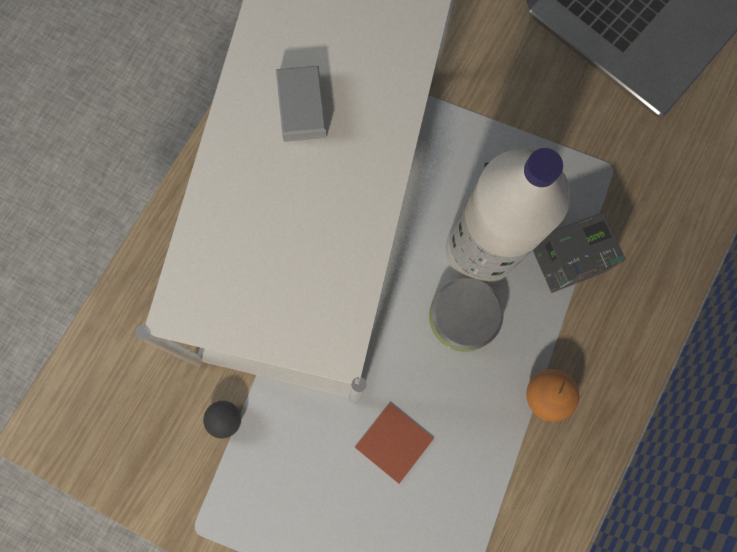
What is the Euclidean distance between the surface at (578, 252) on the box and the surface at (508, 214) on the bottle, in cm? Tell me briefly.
21.5 centimeters or so.
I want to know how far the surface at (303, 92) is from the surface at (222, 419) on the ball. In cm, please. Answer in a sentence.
My estimate is 38.4 centimeters.
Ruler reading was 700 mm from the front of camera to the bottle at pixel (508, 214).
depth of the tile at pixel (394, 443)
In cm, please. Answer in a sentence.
It's 89.9 centimeters away.
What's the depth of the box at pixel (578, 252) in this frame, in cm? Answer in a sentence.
The camera is 88 centimeters from the box at pixel (578, 252).
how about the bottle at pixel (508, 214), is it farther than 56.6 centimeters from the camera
yes
